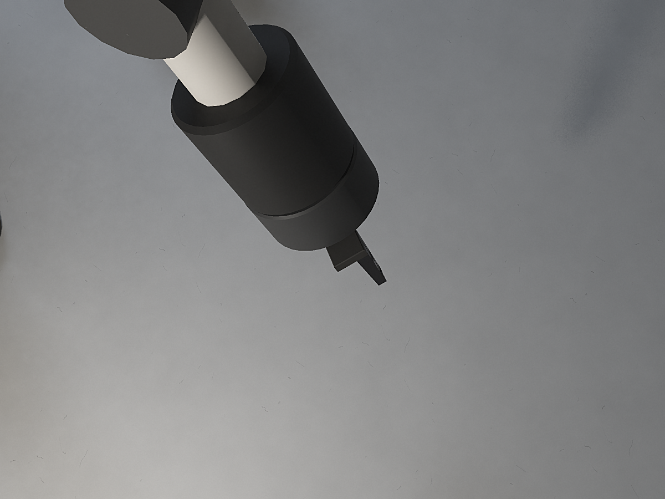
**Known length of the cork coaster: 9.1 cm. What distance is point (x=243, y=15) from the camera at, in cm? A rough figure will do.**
Approximately 84 cm.

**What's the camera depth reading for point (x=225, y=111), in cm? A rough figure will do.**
Approximately 39 cm.

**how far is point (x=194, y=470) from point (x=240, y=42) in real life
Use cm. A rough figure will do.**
Approximately 42 cm.

